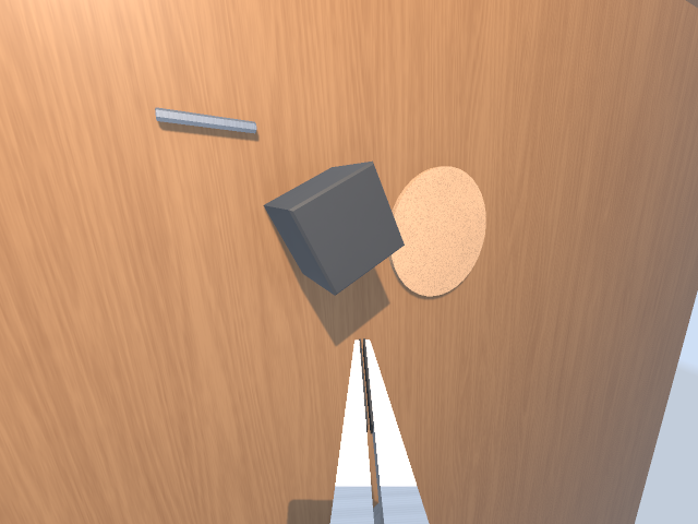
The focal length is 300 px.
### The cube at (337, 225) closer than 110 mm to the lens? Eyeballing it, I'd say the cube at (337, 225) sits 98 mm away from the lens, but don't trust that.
No

